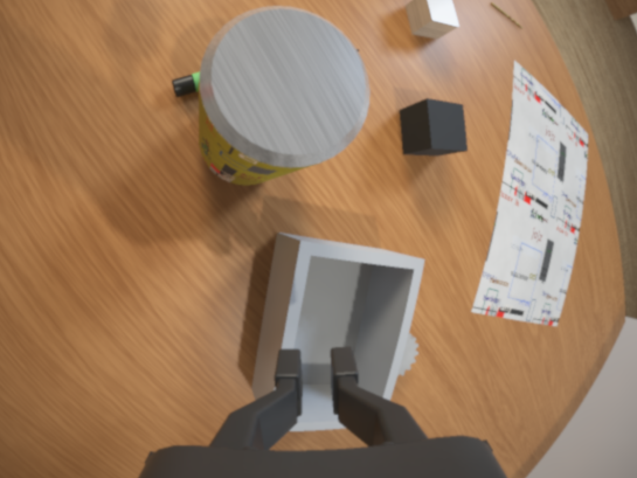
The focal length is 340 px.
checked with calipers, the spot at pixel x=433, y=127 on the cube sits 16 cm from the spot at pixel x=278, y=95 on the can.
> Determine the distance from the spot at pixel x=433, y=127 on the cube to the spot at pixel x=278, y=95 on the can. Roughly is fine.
16 cm.
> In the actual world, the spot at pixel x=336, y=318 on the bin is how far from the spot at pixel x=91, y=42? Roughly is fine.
28 cm.
